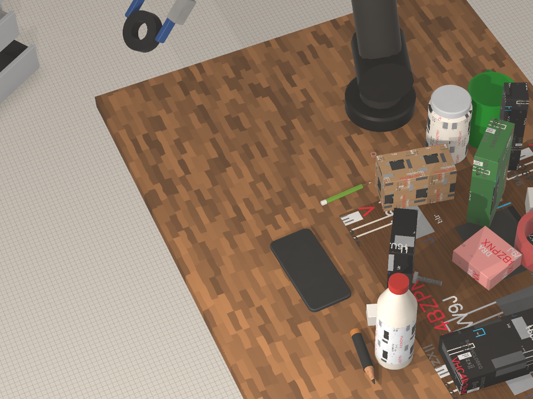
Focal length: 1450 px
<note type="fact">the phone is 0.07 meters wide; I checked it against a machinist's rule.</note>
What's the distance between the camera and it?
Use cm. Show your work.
Physical span = 7.0 cm (given)
Opposite edges: (291, 281), (328, 258)
Span in the image = √((328 − 291)² + (281 − 258)²) = 44 px
Distance = focal length × physical span ÷ span in the image = 1450 × 7.0 ÷ 44 = 230.7 cm
